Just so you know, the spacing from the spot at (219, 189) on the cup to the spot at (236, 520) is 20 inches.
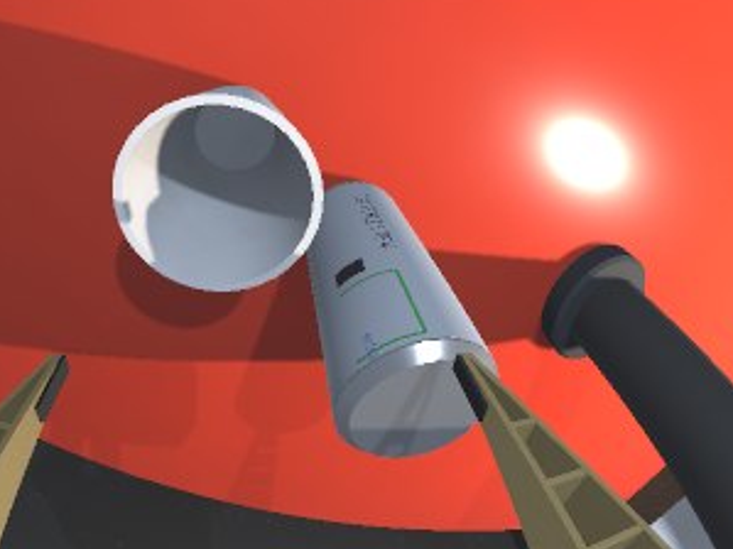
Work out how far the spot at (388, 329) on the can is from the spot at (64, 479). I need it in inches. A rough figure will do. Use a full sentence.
In the real scene, the spot at (388, 329) on the can and the spot at (64, 479) are separated by 20 inches, point to point.
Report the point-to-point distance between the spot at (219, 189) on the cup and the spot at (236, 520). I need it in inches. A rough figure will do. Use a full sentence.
The distance from the spot at (219, 189) on the cup to the spot at (236, 520) is 20 inches.
